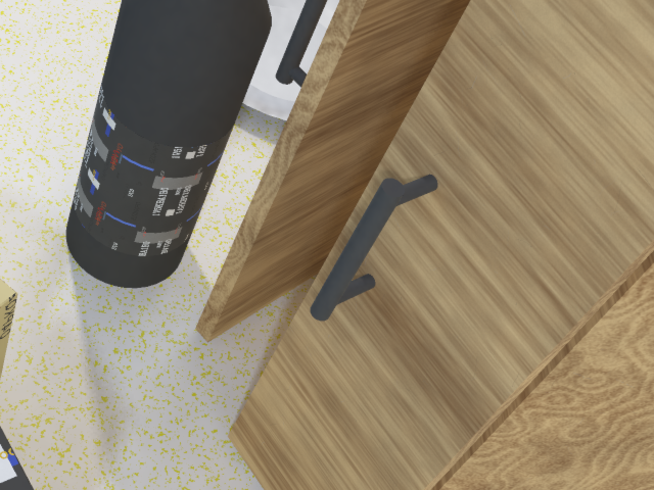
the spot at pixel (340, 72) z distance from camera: 22.9 inches.
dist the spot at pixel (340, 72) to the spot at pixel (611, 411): 8.8 inches.
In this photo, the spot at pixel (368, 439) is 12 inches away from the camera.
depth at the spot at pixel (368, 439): 12 inches.
